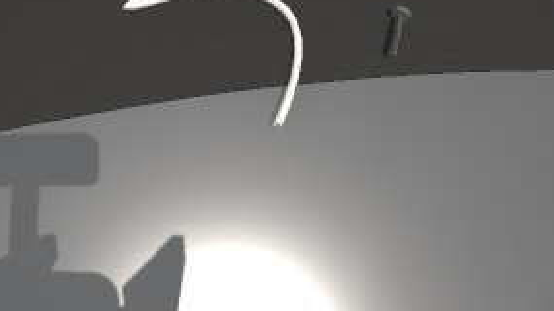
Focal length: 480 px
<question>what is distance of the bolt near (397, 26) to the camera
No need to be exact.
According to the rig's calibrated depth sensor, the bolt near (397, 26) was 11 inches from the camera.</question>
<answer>11 inches.</answer>
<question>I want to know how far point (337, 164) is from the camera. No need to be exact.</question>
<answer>10 inches.</answer>
